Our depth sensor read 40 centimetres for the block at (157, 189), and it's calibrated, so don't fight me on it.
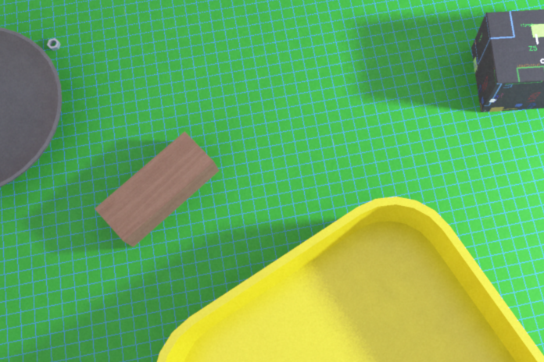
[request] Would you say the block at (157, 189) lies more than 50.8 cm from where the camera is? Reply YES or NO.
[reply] NO
